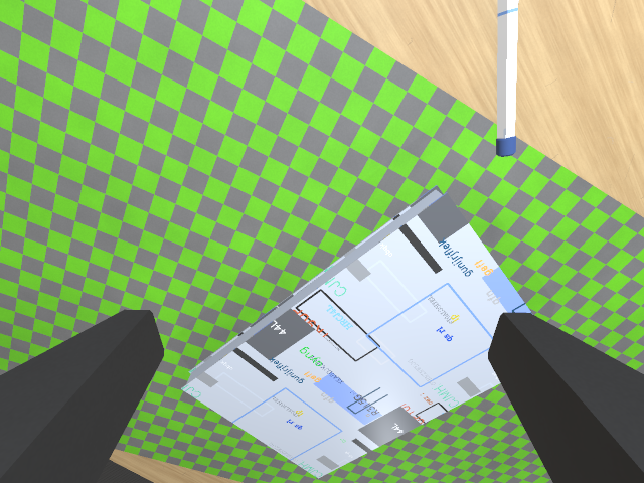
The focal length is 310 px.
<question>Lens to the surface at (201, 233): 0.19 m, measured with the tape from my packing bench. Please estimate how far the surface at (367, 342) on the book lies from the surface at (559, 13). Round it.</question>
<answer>0.2 m</answer>
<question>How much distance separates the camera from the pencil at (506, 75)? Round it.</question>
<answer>0.15 m</answer>
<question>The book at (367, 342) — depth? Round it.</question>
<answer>0.21 m</answer>
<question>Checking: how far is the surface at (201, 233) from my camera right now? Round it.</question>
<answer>0.19 m</answer>
